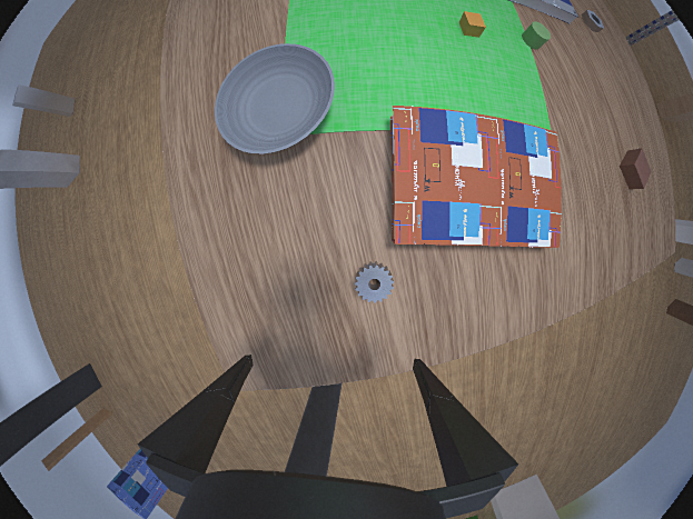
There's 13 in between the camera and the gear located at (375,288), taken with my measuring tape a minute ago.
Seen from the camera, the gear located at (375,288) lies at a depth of 13 in.
